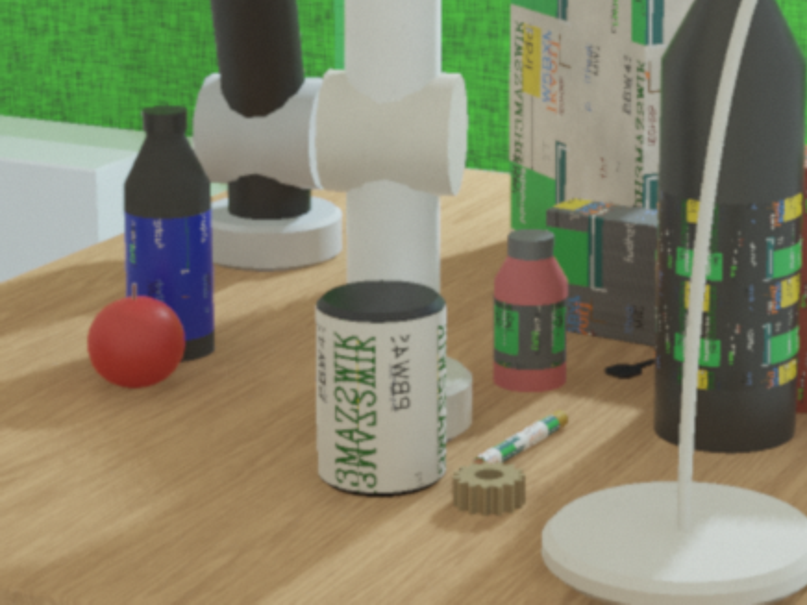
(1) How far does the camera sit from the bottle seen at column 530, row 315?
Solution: Around 1.54 m.
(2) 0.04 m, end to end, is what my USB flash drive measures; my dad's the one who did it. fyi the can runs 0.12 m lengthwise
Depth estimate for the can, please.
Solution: Around 1.3 m.
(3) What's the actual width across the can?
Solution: Around 0.07 m.
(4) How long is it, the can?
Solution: 0.12 m.
